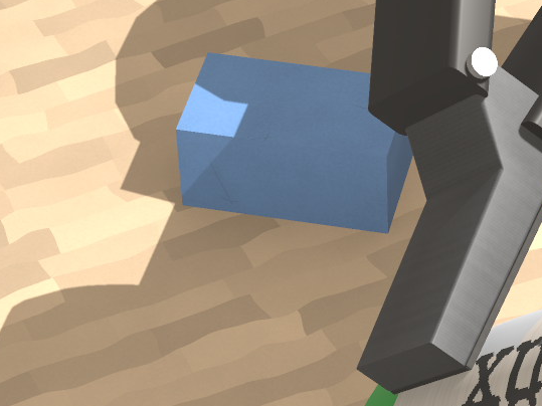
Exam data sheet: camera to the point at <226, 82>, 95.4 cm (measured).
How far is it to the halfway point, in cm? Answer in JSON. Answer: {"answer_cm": 47.7}
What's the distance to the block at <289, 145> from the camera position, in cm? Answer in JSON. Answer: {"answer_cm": 92.9}
